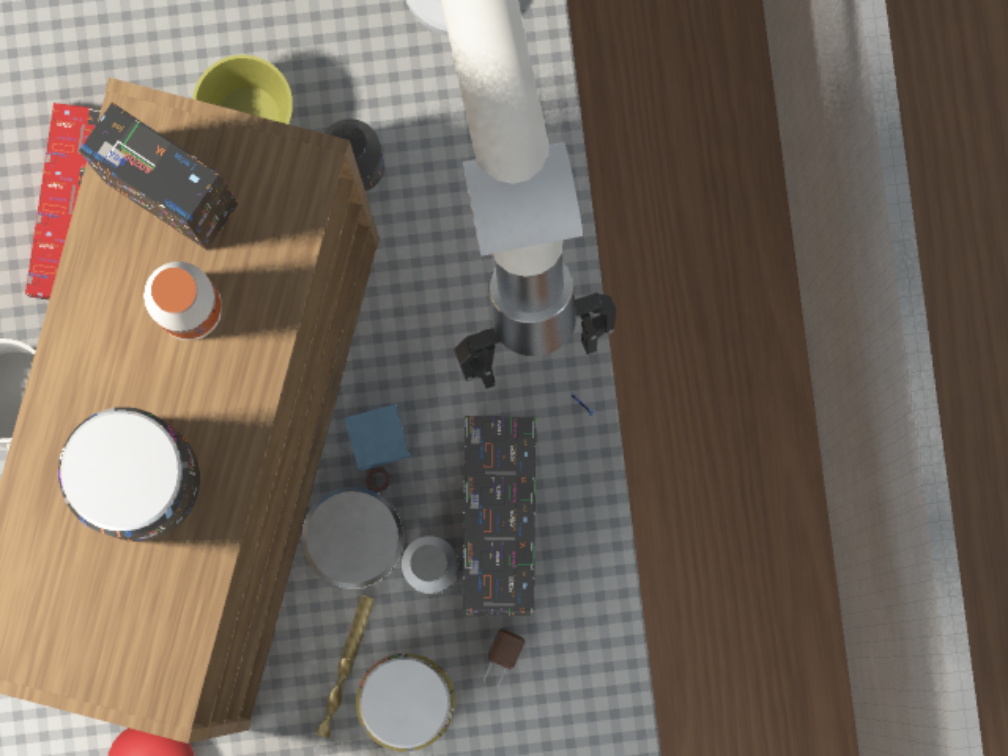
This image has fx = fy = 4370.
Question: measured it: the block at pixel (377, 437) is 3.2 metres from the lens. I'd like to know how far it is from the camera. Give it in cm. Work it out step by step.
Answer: Distance = 320.0 cm (as stated)
No estimate is needed, so the answer is 320.0 cm.
